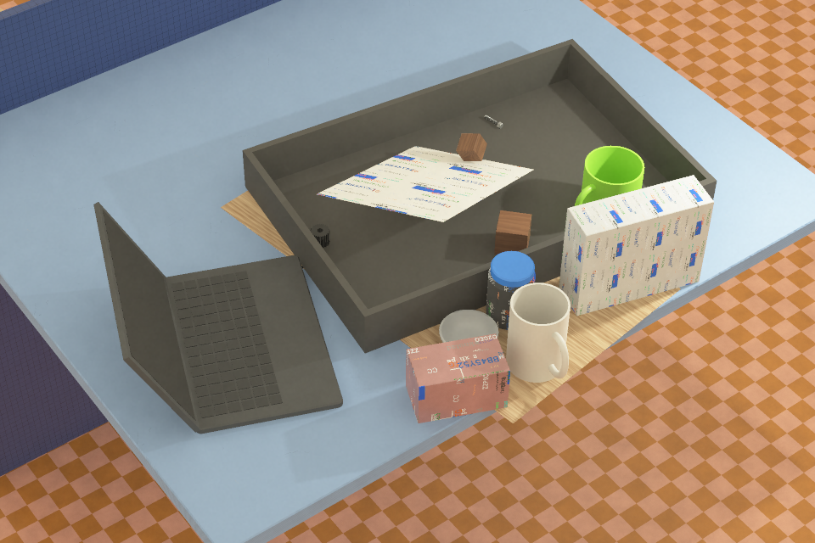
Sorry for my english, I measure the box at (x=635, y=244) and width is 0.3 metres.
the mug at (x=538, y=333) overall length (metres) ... 0.19
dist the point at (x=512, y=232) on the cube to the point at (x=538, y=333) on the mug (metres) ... 0.35
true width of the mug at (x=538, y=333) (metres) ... 0.11
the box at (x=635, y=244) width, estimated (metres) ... 0.3
